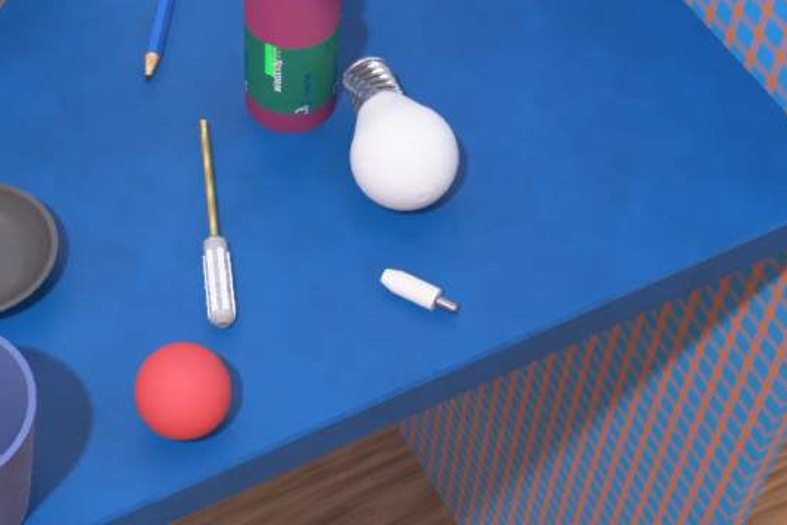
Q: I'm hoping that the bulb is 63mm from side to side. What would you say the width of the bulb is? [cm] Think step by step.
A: Depth: about 78.8 cm
Opposite edges: (352, 172), (421, 105)
Apparent size = sqrt((421 - 352)^2 + (172 - 105)^2) = 96 px
Focal length: about 1640 px
True size = depth * apparent size / focal length = 78.8 * 96 / 1640 = 4.6 cm
